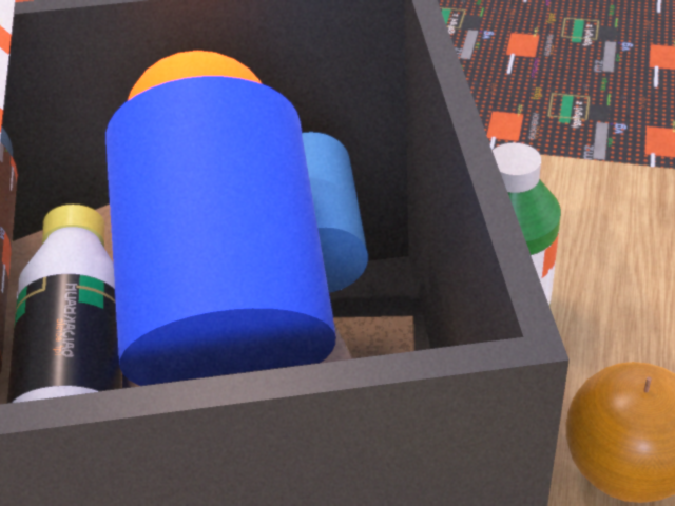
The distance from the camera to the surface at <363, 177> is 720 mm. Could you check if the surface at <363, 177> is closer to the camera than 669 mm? no
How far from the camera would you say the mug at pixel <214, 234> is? 429 mm
